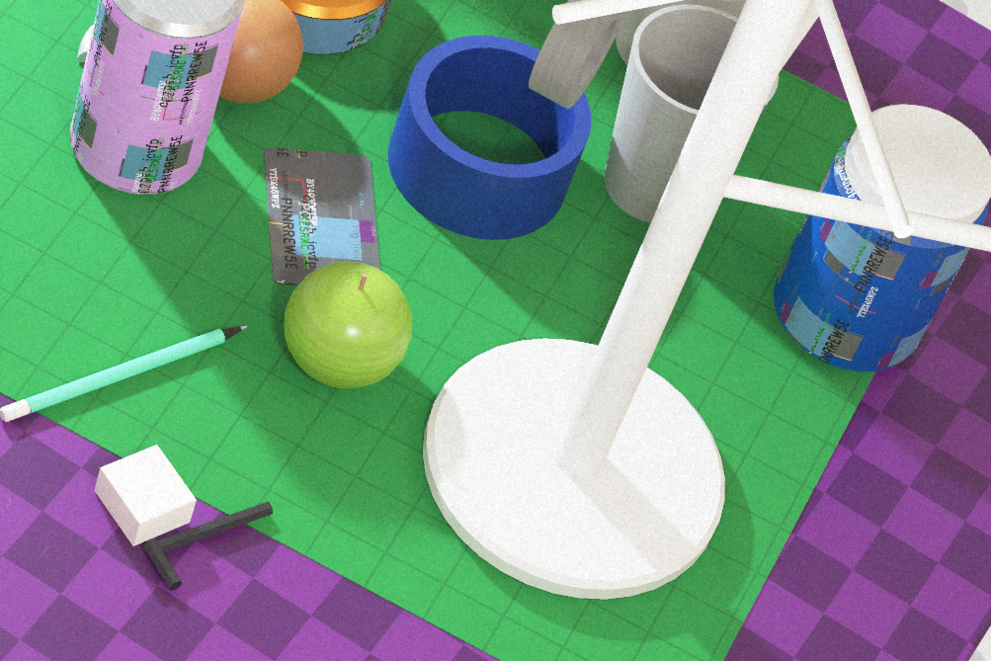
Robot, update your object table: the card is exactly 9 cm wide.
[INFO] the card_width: 9 cm
